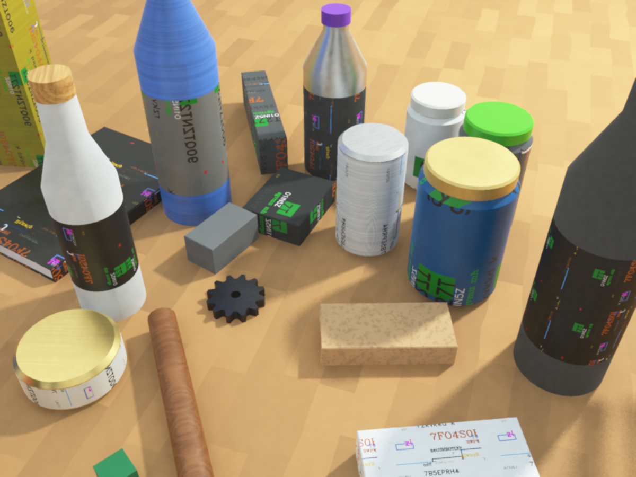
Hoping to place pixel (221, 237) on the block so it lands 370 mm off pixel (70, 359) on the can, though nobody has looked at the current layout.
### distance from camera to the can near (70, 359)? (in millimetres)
I'd estimate 517 mm.

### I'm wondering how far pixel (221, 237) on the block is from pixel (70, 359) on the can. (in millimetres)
I'd say 184 mm.

